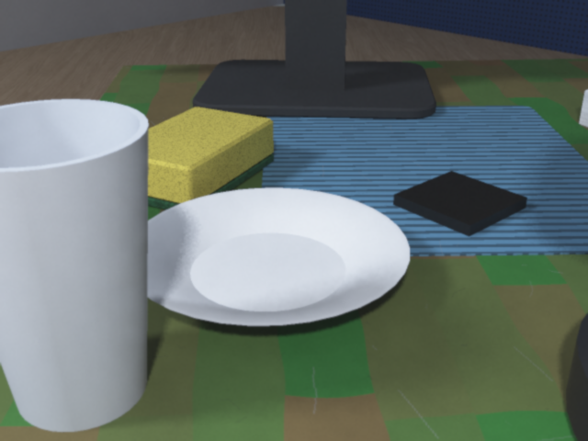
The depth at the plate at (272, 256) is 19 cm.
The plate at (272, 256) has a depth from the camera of 19 cm.
